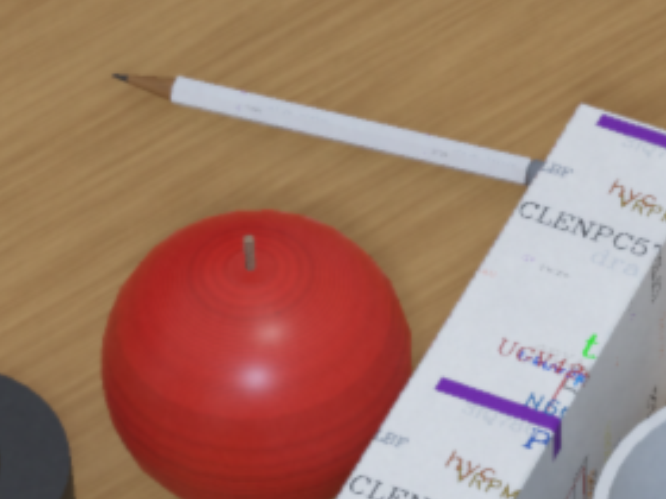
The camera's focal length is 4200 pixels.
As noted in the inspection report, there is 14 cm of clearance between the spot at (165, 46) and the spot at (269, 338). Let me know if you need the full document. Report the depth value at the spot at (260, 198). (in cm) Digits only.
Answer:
86.4
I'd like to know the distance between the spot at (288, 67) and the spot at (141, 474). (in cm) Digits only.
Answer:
11.3
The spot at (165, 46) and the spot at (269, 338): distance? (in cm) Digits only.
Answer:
14
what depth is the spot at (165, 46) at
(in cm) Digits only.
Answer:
89.5
